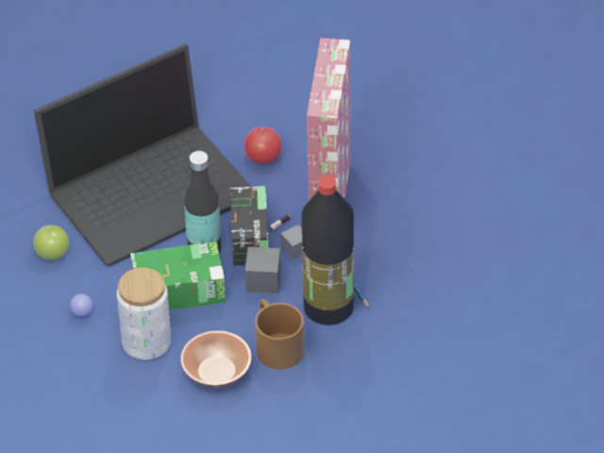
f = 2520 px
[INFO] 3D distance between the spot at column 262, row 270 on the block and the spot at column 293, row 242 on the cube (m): 0.1
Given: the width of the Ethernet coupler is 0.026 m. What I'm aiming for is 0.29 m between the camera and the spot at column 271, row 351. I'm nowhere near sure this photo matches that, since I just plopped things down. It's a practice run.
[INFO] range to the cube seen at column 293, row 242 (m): 4.44
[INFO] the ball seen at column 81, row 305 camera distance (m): 4.35
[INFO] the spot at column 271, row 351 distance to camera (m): 4.26
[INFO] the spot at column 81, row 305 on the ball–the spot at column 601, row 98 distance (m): 1.08
